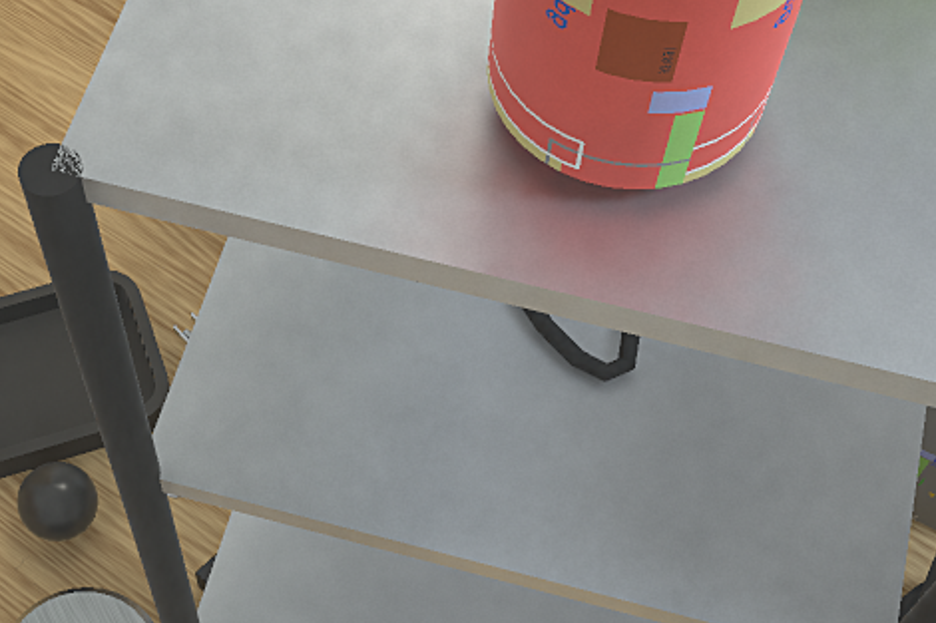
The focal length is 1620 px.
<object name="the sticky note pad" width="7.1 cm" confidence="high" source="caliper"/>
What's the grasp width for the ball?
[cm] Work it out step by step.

Depth ≈ 85.1 cm
Edge pixels: (28, 530), (85, 474)
Span in pixels = √((85 - 28)² + (530 - 474)²) = 80 px
Actual span = depth × span in pixels / focal length = 85.1 × 80 / 1620 = 4.2 cm
